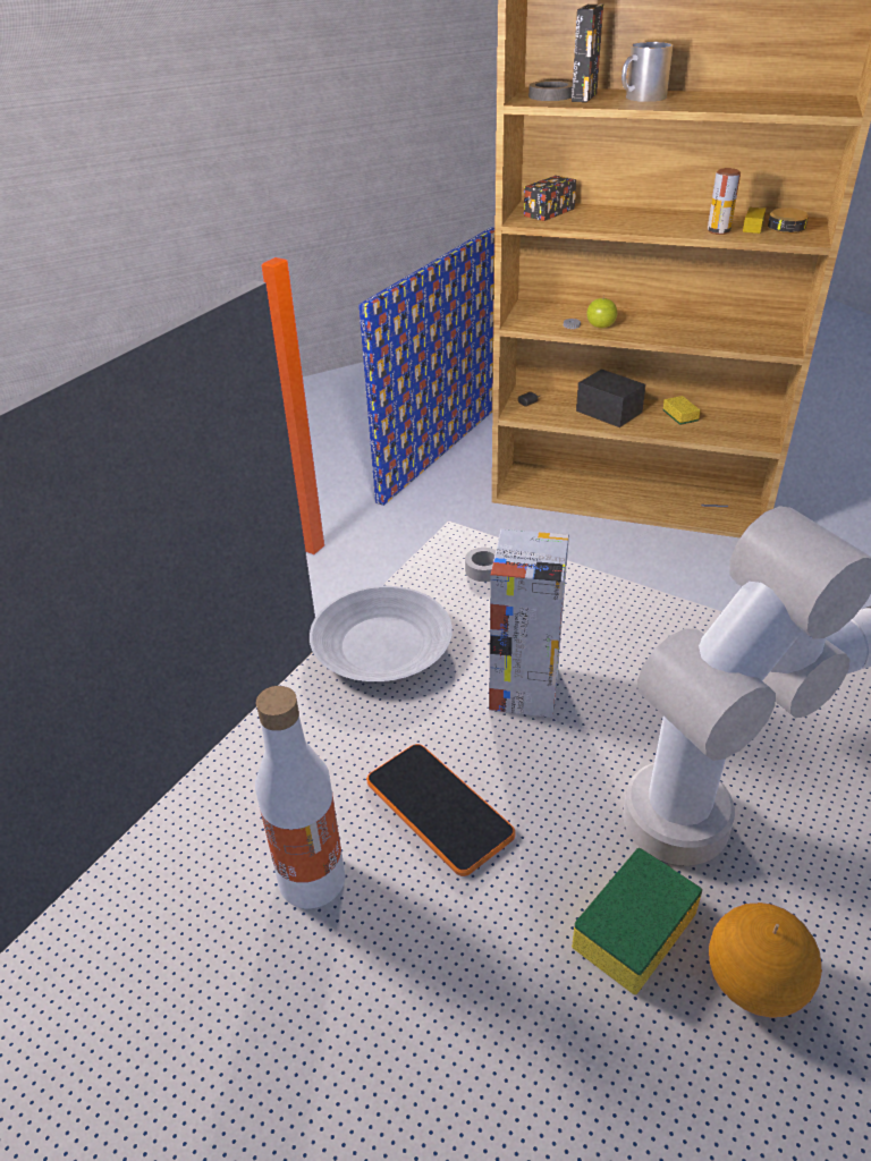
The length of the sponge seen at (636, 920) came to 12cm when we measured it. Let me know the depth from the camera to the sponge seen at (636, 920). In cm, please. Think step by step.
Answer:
Physical size ≈ 12.0 cm (your figure)
Edges: (598, 967), (671, 869)
Size in pixels = √((671 − 598)² + (967 − 869)²) = 122 px
Focal length ≈ 890 px
Distance = focal length × physical size / size in pixels = 890 × 12.0 / 122 = 87.5 cm
